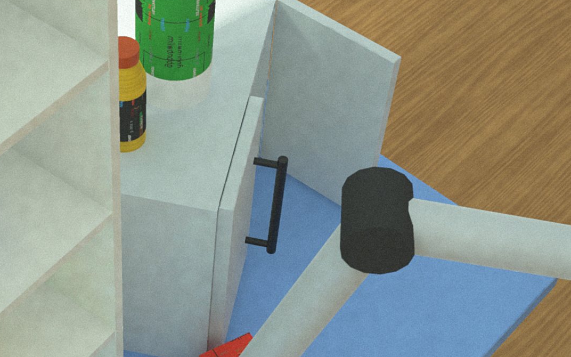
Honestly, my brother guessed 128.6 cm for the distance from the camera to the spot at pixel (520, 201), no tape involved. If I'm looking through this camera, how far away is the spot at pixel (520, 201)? Roughly 270.3 cm.
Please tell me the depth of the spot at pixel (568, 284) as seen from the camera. 255.4 cm, roughly.
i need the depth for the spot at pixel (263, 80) 139.9 cm, roughly.
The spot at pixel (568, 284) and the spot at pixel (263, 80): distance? Looks like 136 cm.
